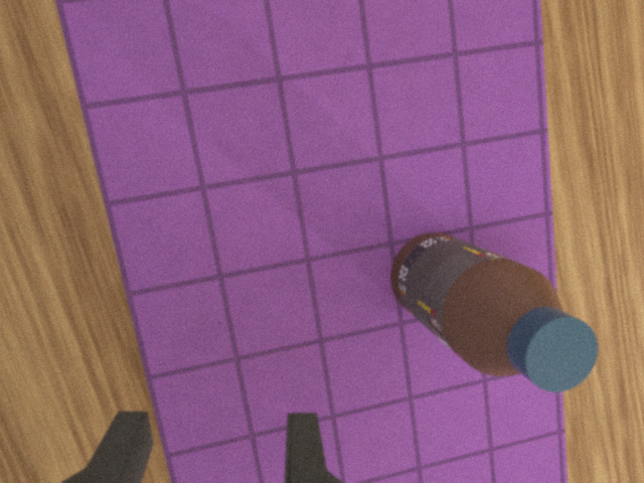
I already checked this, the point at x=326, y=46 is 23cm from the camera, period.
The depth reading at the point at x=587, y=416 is 29.5cm.
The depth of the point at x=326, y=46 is 23cm.
